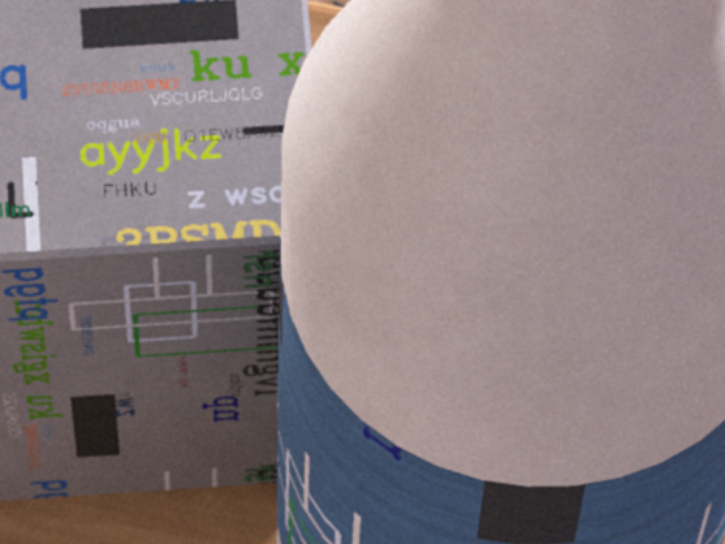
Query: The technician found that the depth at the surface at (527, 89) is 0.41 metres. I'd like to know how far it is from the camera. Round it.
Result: Measured from the camera, the surface at (527, 89) is 0.41 metres away.
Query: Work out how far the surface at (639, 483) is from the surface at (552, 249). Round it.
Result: The 3D distance between the surface at (639, 483) and the surface at (552, 249) comes to 0.06 metres.
